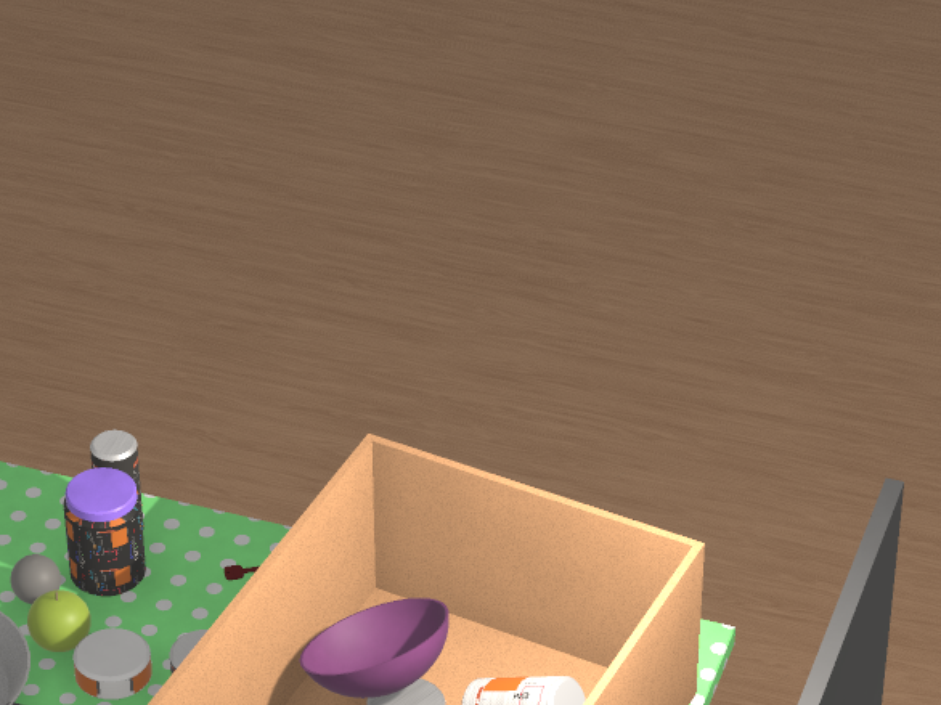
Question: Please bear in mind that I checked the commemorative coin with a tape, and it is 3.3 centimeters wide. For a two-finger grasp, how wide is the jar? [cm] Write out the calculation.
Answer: Distance from the camera ~ 414.2 cm
Opposite edges: (66, 534), (142, 528)
Apparent size = sqrt((142 - 66)**2 + (534 - 528)**2) = 76 px
Focal length ~ 3710 px
Physical size = distance from the camera * apparent size / focal length = 414.2 * 76 / 3710 = 8.5 cm
